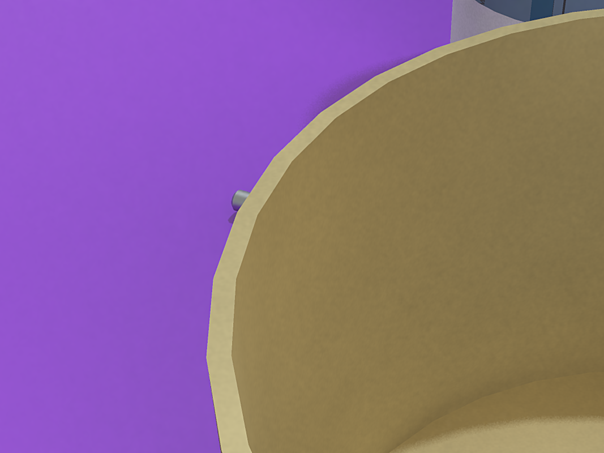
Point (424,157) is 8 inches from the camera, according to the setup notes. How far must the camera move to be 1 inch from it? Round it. 7 inches.
